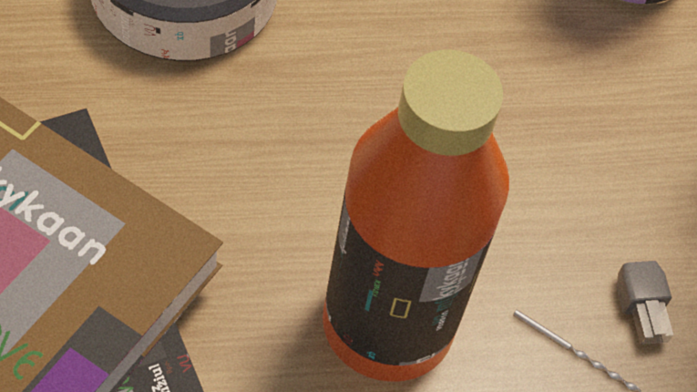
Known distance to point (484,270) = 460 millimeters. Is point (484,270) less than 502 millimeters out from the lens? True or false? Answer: true
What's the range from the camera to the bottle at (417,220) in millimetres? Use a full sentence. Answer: The bottle at (417,220) is at a depth of 354 millimeters.
